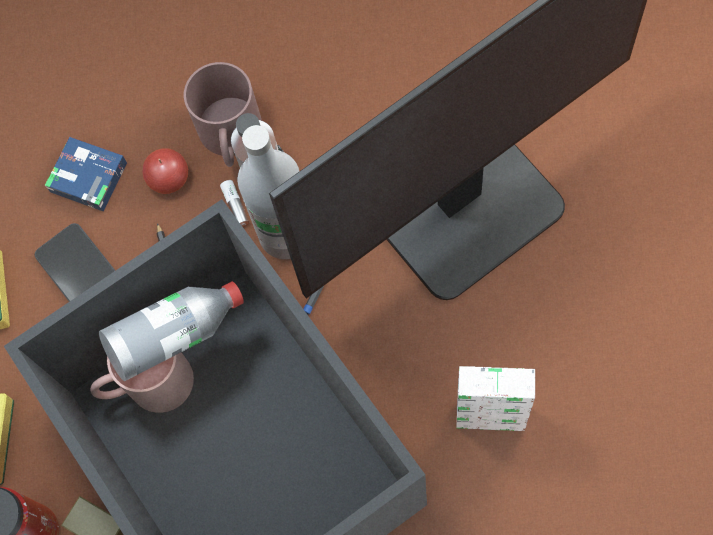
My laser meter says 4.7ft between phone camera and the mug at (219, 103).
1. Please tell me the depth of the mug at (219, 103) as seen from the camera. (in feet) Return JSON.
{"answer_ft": 4.7}
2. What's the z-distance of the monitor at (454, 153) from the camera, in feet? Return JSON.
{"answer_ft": 3.9}
